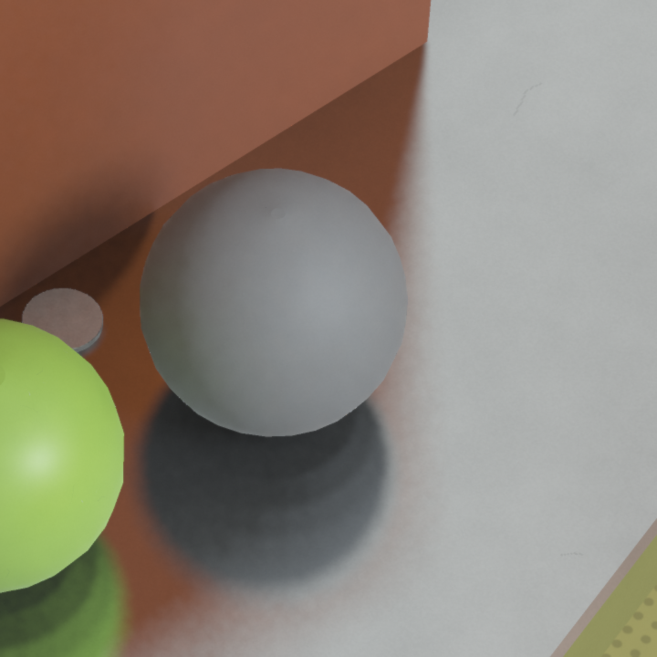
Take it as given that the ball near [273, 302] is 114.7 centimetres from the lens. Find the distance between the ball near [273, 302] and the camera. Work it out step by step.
Depth ≈ 114.7 cm (your figure)
No estimate is needed, so the answer is 114.7 cm.
